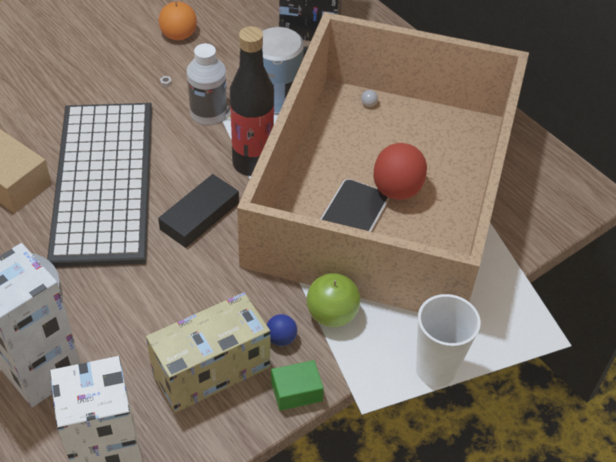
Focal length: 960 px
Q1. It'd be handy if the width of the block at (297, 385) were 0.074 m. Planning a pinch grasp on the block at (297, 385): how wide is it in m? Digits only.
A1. 0.058

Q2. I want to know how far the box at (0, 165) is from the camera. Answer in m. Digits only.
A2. 1.323

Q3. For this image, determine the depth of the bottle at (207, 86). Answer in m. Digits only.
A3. 1.385

